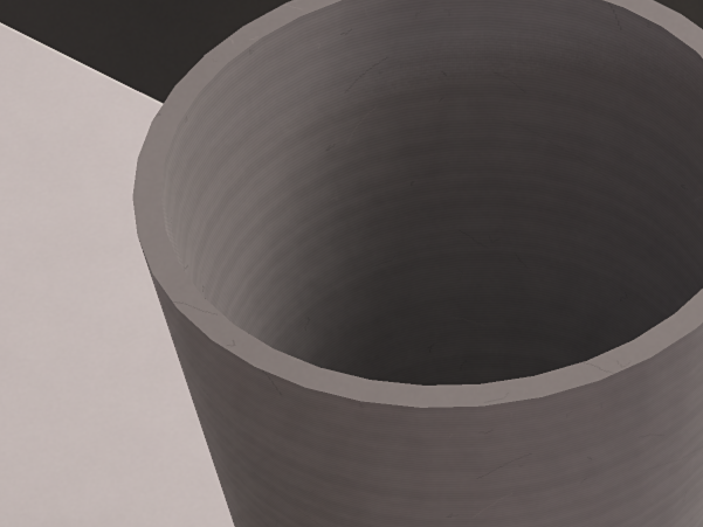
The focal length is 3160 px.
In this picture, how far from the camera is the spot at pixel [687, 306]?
roughly 12.6 in
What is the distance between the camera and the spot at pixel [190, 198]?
roughly 13.7 in
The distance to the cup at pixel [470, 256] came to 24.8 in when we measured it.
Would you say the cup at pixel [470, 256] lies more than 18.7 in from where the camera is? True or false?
true
